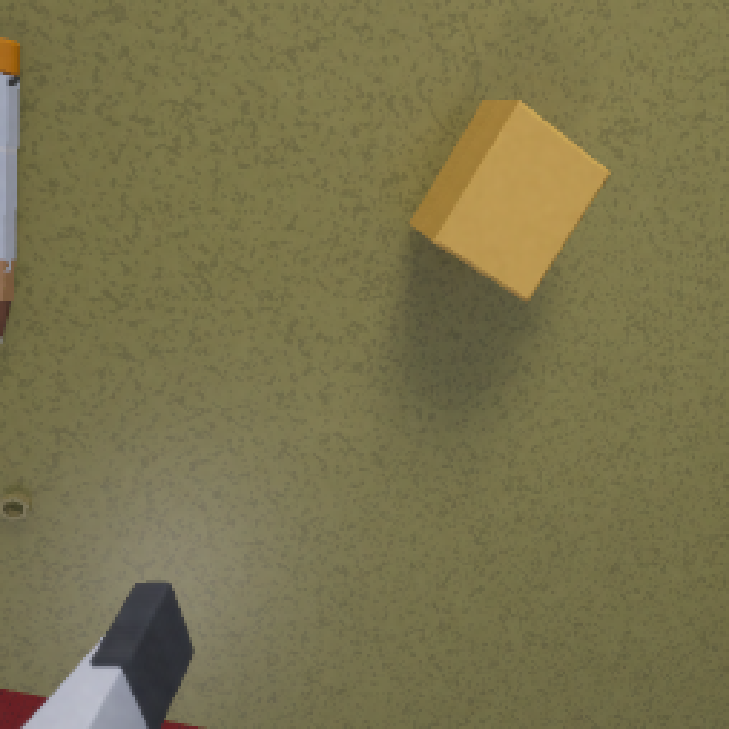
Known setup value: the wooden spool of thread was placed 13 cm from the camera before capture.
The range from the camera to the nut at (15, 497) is 33 cm.
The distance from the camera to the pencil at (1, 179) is 29 cm.
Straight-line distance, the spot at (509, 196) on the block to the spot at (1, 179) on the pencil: 17 cm.
